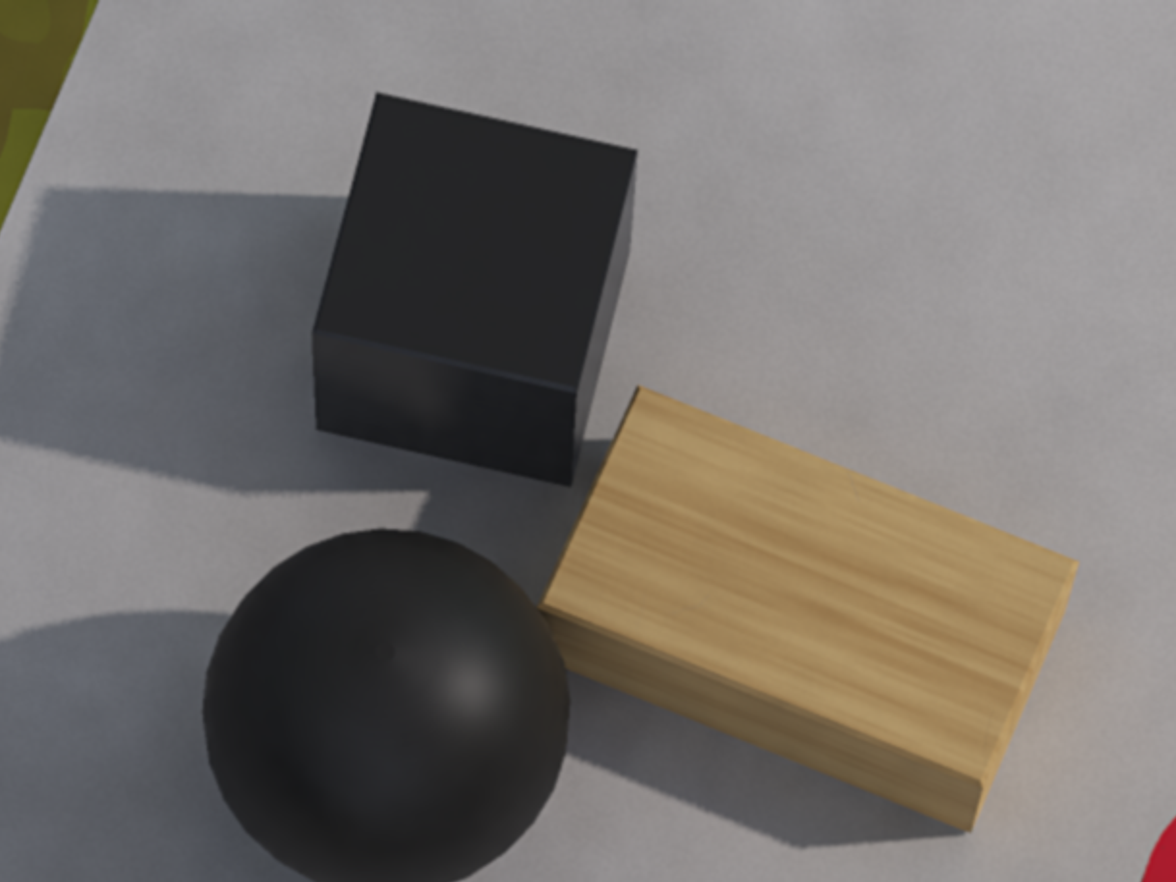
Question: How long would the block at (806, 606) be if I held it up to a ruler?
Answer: Estimated 7.3 centimetres.

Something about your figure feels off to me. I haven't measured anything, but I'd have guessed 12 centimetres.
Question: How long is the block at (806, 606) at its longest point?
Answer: Maybe 7.3 centimetres.

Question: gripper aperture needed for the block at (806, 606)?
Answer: That'd be about 4.4 centimetres.

